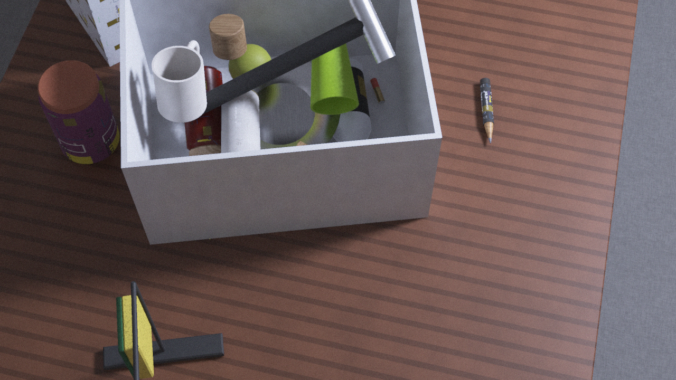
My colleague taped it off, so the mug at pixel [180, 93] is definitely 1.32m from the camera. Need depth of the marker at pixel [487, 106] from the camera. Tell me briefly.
Seen from the camera, the marker at pixel [487, 106] lies at a depth of 1.53m.
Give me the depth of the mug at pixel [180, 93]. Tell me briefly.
The camera sees the mug at pixel [180, 93] at a depth of 1.32m.
